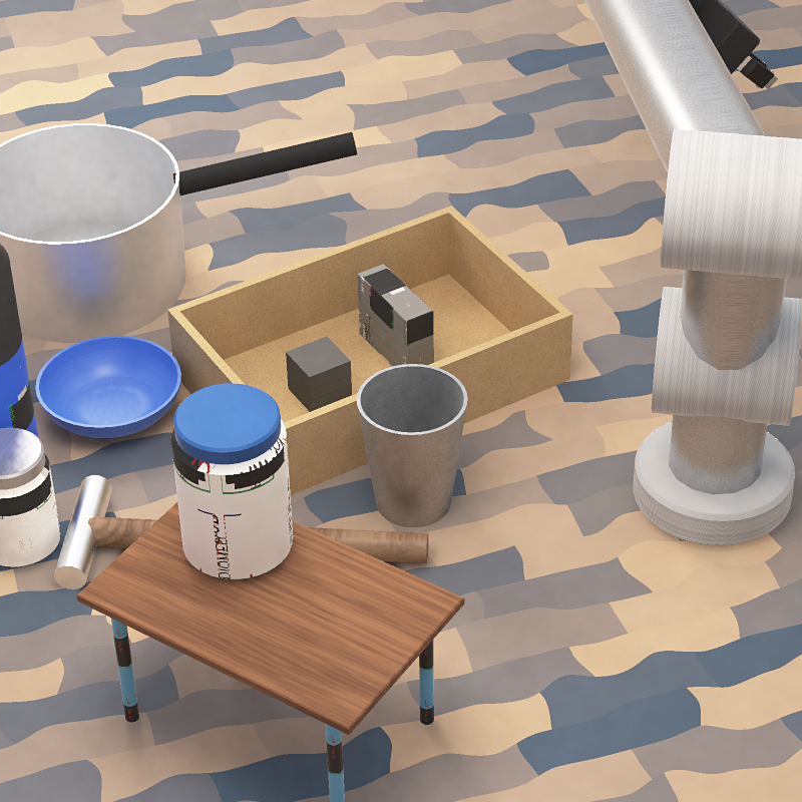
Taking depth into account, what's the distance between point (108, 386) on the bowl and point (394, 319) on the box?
approx. 0.27 metres
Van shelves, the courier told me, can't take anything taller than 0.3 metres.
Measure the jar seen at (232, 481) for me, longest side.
approx. 0.14 metres
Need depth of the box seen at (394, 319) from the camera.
approx. 1.92 metres
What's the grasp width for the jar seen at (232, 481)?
approx. 0.08 metres
